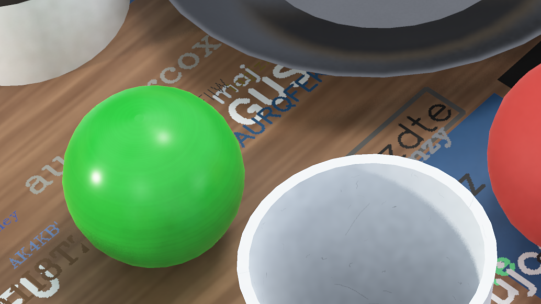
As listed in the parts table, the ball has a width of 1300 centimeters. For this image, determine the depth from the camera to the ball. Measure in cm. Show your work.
1300 centimeters can't be right, so I'll go by the picture.
Real size ~ 5.6 cm
Edge pixels: (64, 197), (241, 156)
Size in the image = sqrt((241 - 64)**2 + (197 - 156)**2) = 182 px
Focal length ~ 1960 px
Distance from the camera = focal length * real size / size in the image = 1960 * 5.6 / 182 = 60.3 cm
